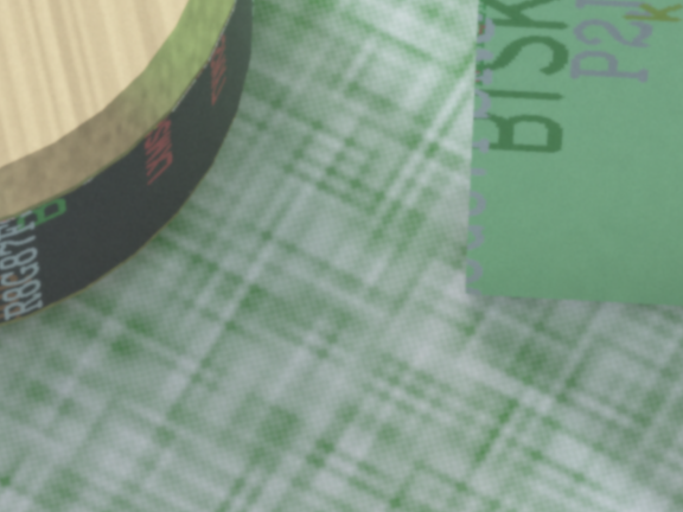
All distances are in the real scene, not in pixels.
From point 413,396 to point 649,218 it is 4cm.
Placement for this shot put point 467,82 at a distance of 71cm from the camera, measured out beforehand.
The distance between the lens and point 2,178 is 67cm.
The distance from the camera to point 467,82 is 71cm.
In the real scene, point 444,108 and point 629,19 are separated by 8cm, point to point.
